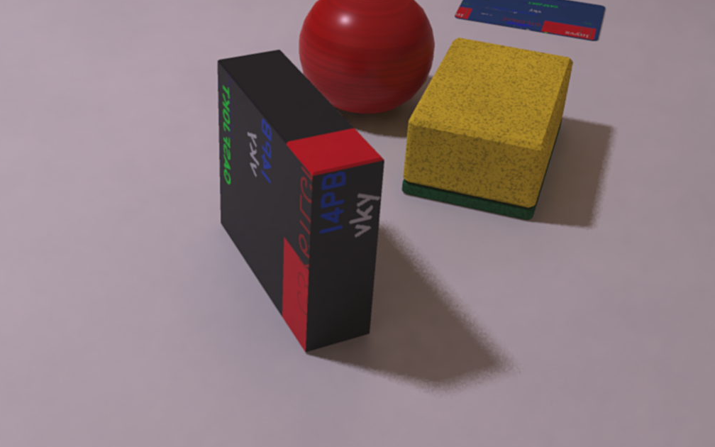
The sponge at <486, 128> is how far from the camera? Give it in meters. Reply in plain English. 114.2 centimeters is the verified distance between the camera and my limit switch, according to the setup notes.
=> It's roughly 0.443 metres from the lens.
